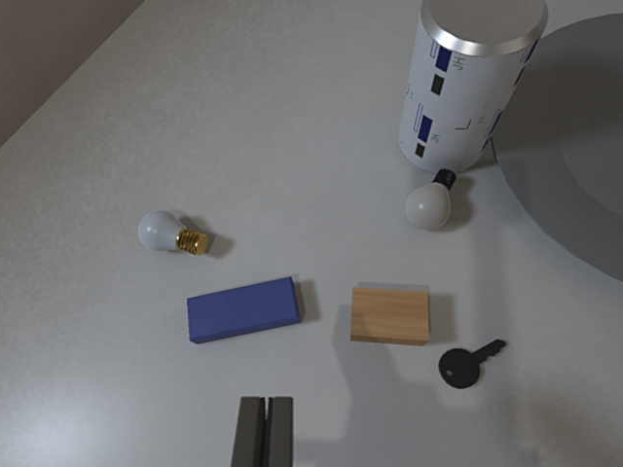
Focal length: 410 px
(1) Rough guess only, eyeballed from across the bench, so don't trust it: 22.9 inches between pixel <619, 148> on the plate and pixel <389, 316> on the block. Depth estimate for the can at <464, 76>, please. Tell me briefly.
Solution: Close to 9 inches.
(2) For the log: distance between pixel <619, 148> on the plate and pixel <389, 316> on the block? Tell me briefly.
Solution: Estimated: 8.7 inches.
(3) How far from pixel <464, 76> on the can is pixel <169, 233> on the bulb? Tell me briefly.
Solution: Looks like 8.4 inches.
